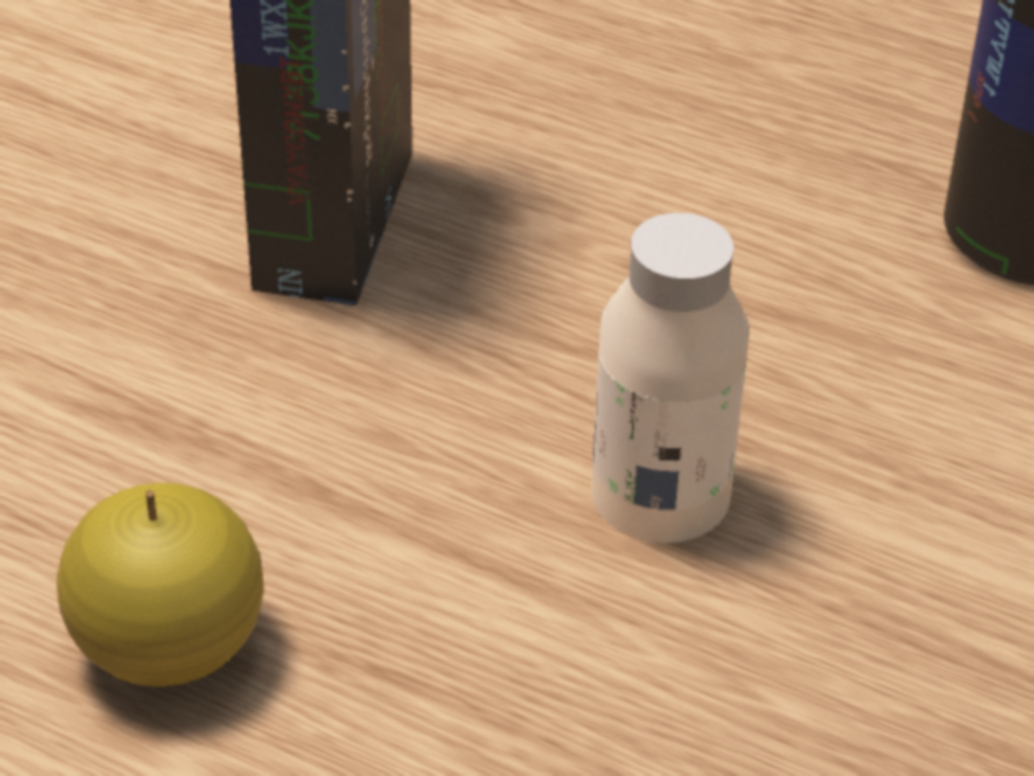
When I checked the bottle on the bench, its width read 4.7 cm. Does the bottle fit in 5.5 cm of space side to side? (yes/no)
yes

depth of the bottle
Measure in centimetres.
That's 74.8 cm.

